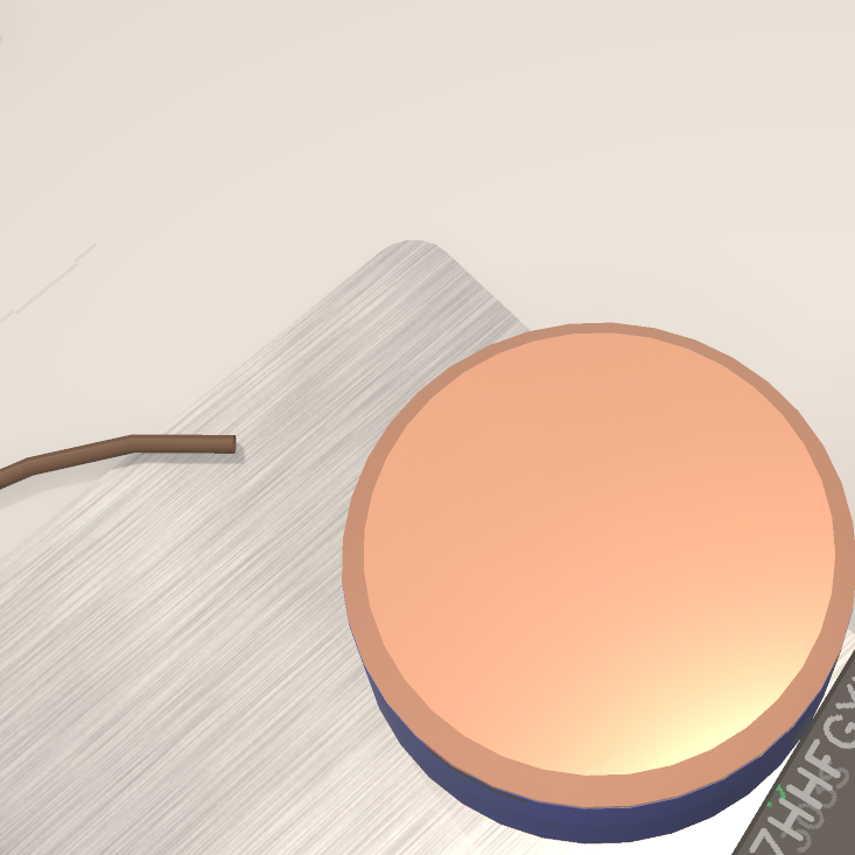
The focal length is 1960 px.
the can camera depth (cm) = 31.7
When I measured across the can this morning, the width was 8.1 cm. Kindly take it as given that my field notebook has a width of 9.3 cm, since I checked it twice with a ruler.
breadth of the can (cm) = 8.1
